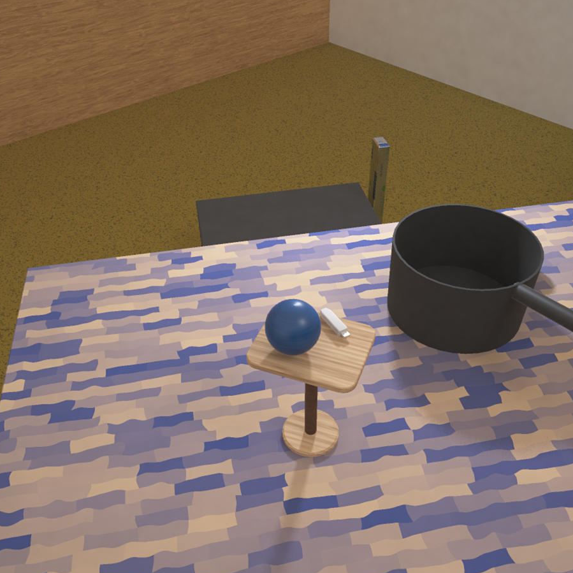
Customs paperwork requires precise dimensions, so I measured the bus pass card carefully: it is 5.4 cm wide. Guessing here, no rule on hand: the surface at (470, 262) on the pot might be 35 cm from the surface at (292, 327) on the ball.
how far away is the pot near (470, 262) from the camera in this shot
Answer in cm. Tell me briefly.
About 96 cm.
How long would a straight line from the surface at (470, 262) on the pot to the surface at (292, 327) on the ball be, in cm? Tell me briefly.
approx 48 cm
